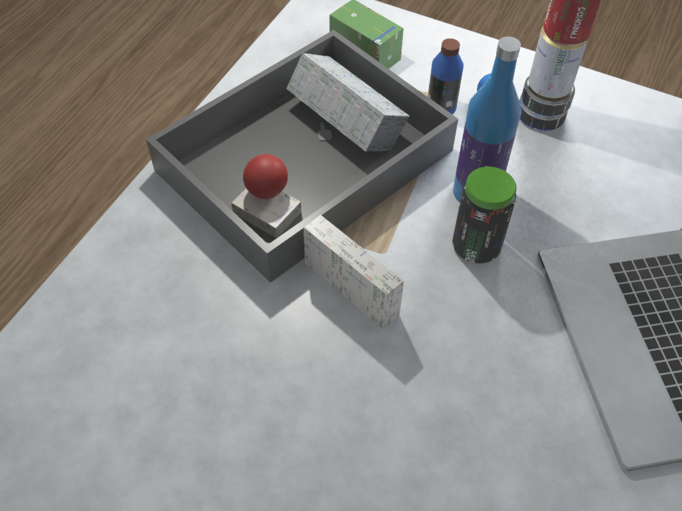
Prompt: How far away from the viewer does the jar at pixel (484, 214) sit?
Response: About 111.9cm

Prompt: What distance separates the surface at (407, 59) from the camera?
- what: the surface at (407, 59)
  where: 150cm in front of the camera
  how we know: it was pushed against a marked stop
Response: 150cm

